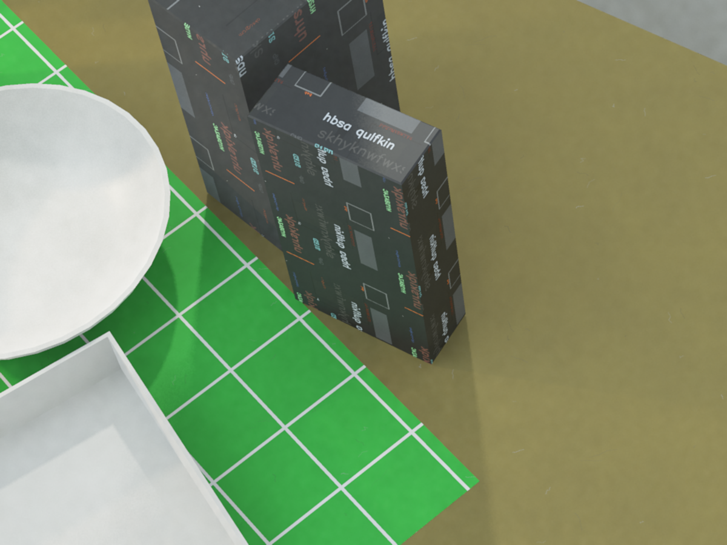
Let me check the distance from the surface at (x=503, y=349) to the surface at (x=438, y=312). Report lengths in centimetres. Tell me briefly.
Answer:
I get 4.8 cm.
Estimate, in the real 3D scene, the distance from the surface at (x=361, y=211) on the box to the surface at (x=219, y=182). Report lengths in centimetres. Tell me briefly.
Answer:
Looks like 16.7 cm.
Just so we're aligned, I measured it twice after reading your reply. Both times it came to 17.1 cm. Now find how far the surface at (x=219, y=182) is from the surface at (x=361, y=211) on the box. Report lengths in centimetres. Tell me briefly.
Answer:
17.1 cm
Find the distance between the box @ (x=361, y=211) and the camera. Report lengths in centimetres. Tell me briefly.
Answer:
99 cm from the camera.
